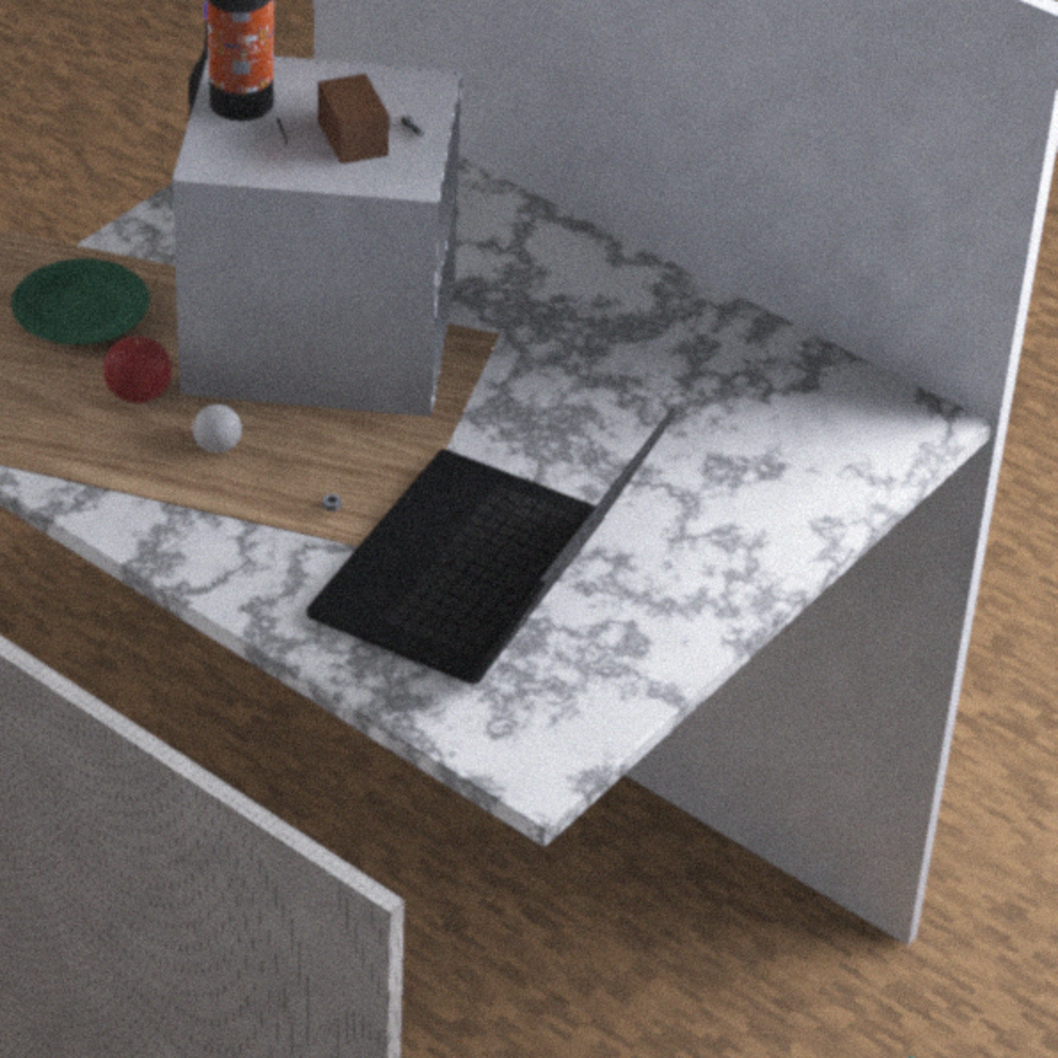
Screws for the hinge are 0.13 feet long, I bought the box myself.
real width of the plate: 0.6 feet
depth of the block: 12.1 feet
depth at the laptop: 11.9 feet
